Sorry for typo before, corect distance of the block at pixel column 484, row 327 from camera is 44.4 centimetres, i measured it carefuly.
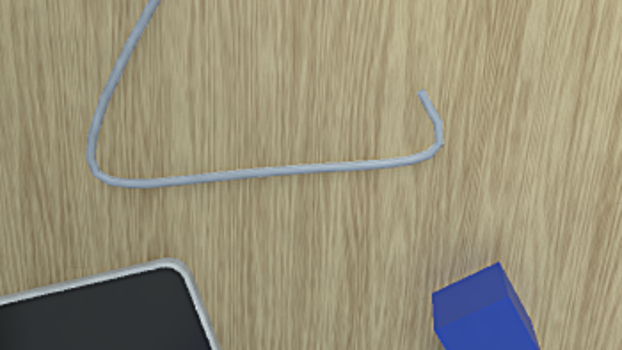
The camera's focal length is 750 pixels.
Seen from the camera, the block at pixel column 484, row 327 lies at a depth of 44.4 centimetres.
